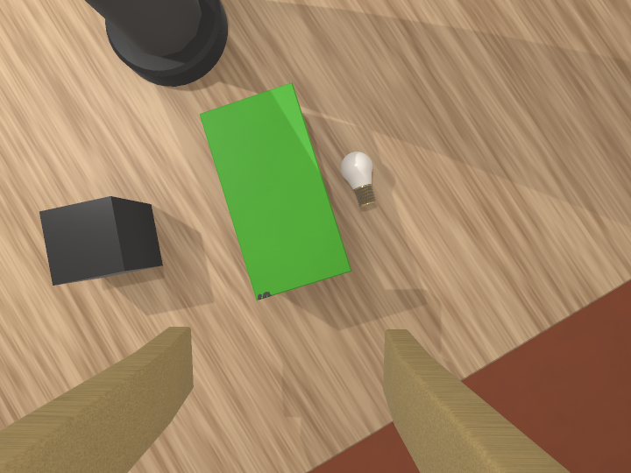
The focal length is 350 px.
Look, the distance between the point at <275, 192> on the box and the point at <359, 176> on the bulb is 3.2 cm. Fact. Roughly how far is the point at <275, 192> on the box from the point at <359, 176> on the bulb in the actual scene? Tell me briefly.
Straight line: 3.2 cm.
